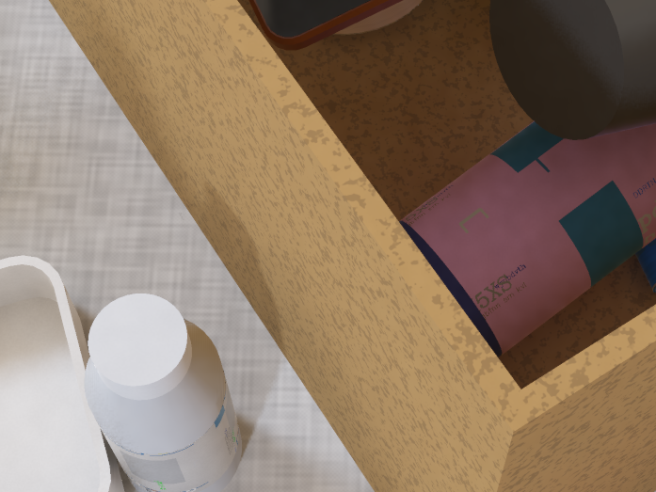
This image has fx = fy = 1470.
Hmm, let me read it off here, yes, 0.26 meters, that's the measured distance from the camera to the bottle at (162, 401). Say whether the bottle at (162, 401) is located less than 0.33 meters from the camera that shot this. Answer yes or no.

Yes

